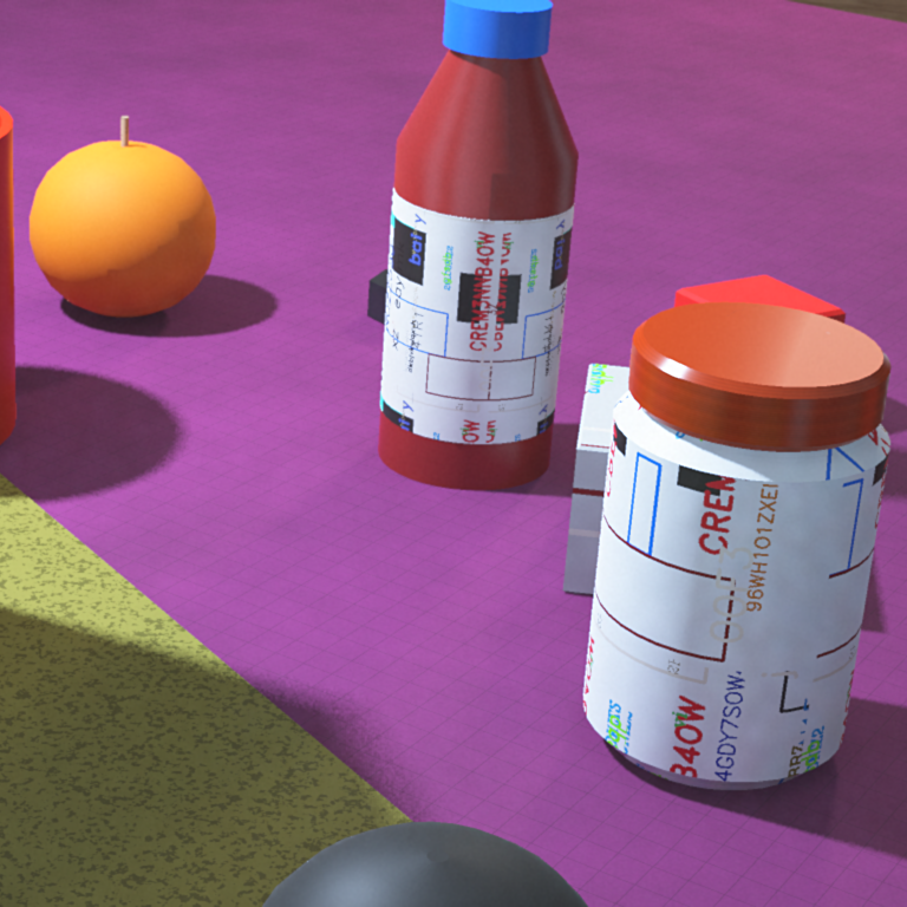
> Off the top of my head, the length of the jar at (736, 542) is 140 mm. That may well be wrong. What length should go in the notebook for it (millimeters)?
111 mm.
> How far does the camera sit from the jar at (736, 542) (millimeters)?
466 mm.
